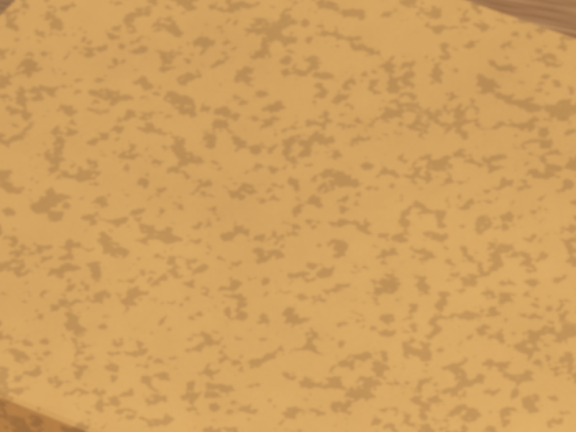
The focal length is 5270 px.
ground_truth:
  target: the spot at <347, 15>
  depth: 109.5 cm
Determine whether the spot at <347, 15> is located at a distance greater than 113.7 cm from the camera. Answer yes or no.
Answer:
No
